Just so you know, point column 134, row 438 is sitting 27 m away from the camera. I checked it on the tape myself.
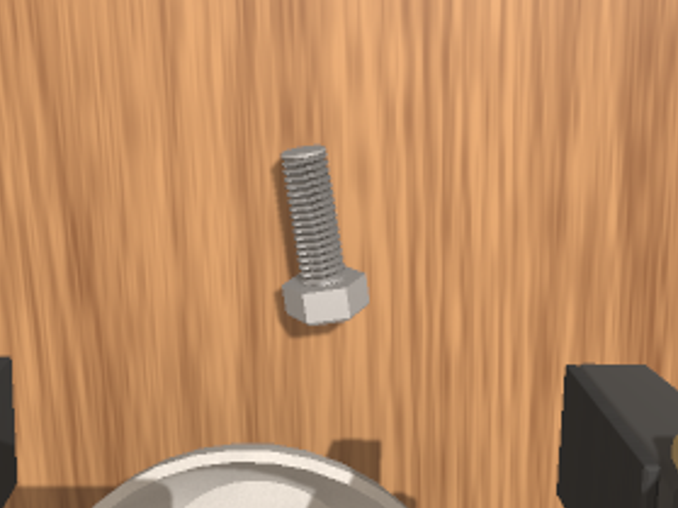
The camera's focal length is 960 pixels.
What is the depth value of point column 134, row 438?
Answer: Roughly 26.8 centimeters. The 27 m figure must have the wrong number or unit.
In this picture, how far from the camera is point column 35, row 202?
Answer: About 24.7 centimeters.
